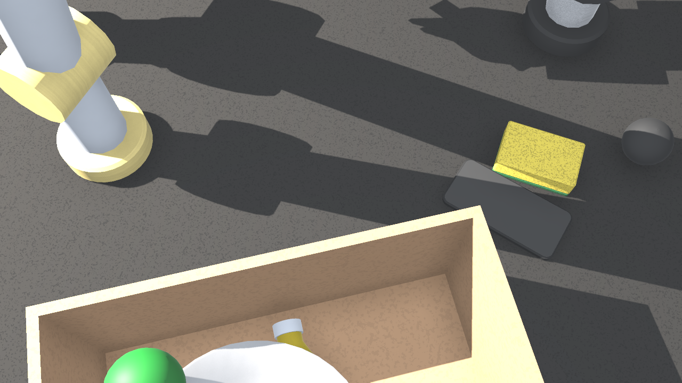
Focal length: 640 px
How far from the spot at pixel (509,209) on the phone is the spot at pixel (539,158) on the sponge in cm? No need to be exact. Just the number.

7

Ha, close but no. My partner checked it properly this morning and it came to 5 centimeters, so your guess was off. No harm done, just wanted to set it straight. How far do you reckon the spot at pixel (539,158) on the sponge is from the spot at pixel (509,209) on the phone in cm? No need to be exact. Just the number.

5

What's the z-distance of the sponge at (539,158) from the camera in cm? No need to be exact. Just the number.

54

